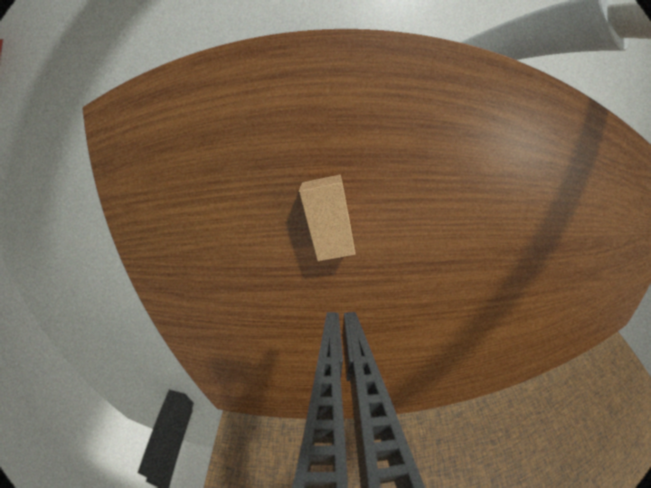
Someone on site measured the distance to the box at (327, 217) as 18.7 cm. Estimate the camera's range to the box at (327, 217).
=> 18.7 cm
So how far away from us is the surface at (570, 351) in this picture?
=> around 37.5 cm
